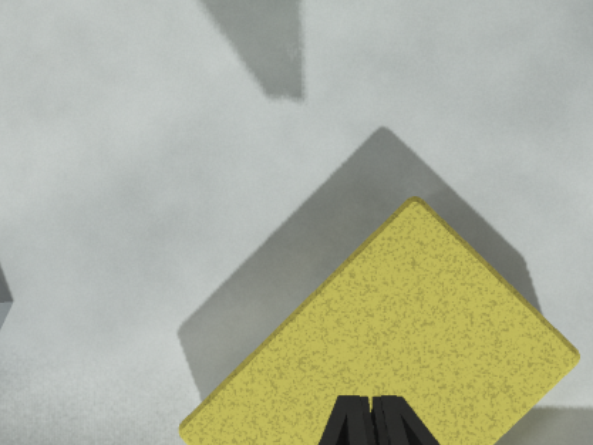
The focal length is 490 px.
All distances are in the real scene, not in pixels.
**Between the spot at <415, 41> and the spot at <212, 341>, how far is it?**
14 centimeters

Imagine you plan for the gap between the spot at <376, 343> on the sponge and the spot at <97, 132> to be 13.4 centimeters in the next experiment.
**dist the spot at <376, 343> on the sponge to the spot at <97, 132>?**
14.1 centimeters

